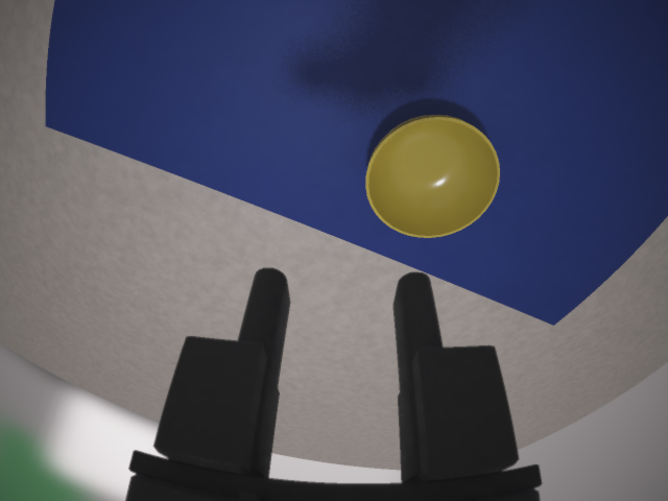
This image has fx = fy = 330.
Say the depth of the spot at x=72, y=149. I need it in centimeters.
113.2 cm
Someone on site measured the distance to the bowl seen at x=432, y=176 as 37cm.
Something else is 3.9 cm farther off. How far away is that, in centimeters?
40.9 cm
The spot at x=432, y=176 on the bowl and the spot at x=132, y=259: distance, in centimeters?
171.2 cm
